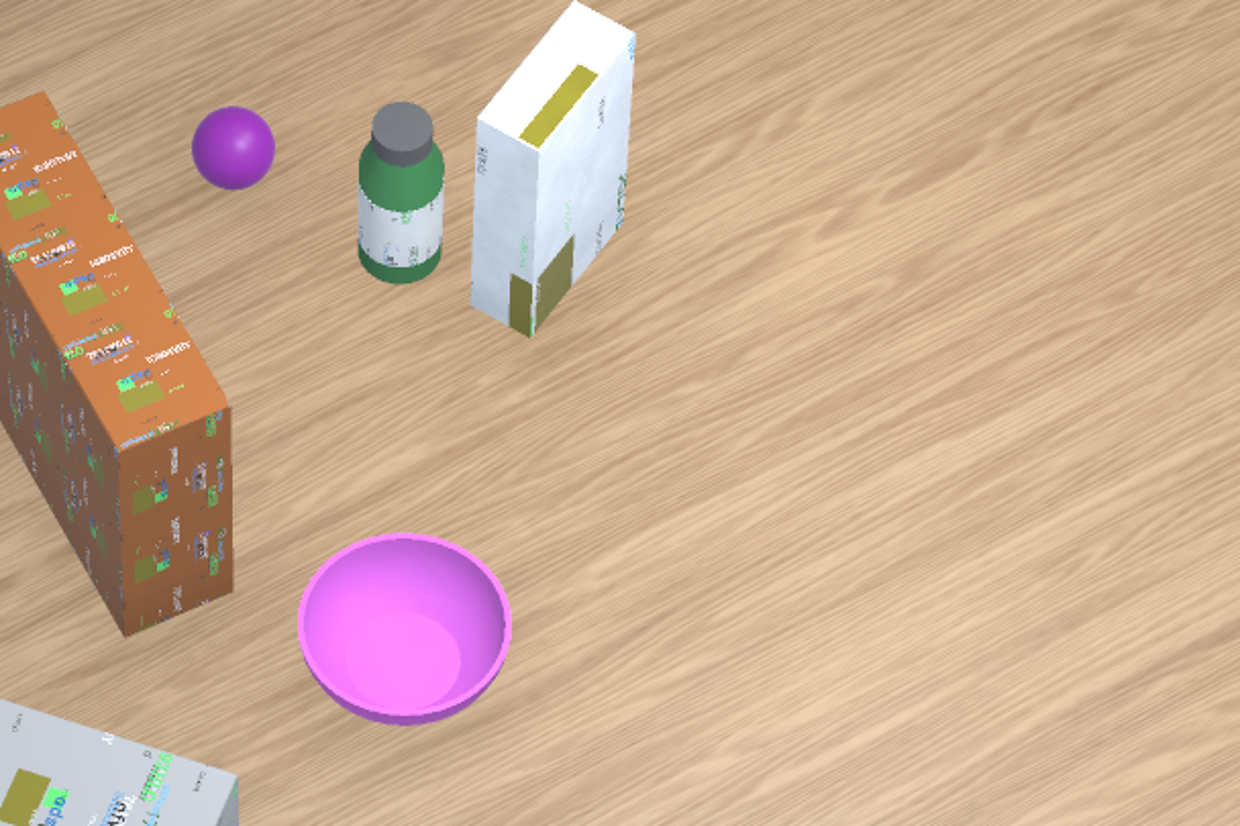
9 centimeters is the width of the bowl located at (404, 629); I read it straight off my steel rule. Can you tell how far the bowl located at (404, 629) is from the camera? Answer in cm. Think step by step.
True span = 9.0 cm, as given
Edges: (298, 629), (510, 629)
Span in pixels = 510 - 298 = 212 px
Focal length ≈ 7310 px
Distance from the camera = focal length · true span / span in pixels = 7310 · 9.0 / 212 = 310.3 cm
